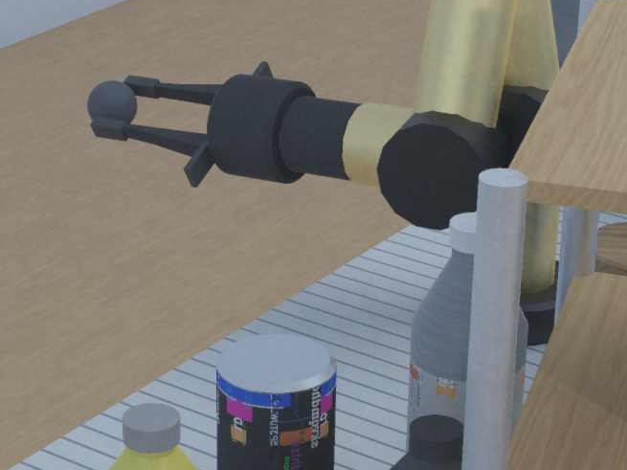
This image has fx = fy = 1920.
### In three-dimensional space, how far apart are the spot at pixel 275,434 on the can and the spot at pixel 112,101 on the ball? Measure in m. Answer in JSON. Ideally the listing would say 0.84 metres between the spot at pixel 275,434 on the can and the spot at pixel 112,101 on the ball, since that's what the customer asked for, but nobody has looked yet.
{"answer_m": 0.44}

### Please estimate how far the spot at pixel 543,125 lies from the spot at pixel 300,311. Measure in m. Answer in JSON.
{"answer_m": 0.62}

